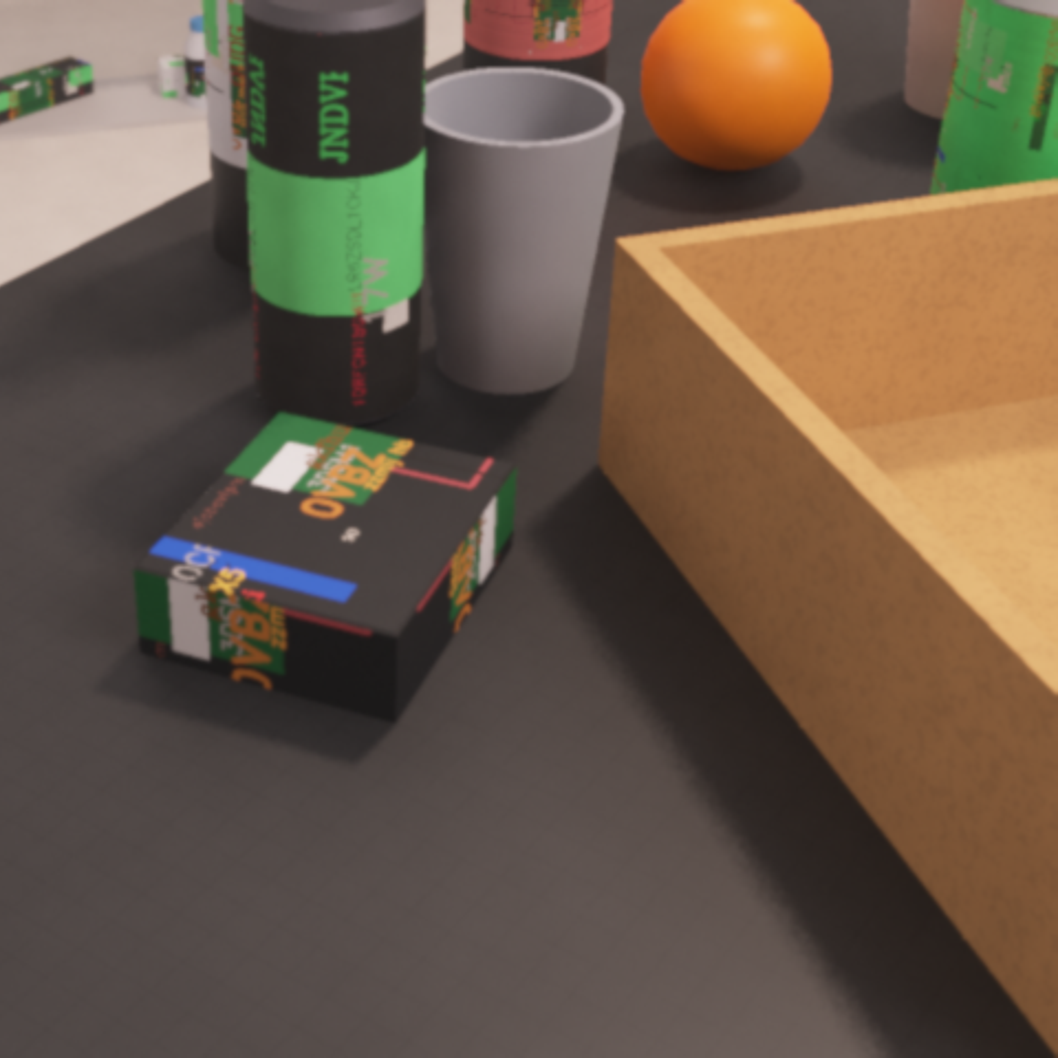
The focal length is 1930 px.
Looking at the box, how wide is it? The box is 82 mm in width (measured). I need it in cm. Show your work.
Real span: about 8.2 cm (from the question)
Answer: 8.2 cm
